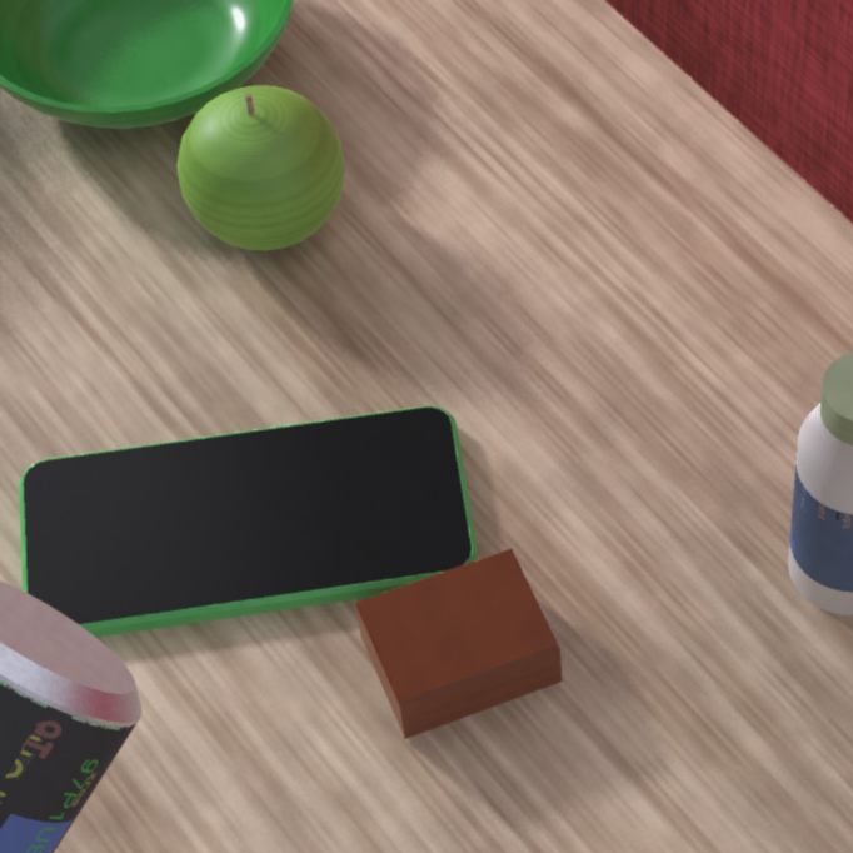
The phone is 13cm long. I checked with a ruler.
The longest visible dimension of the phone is 13cm.
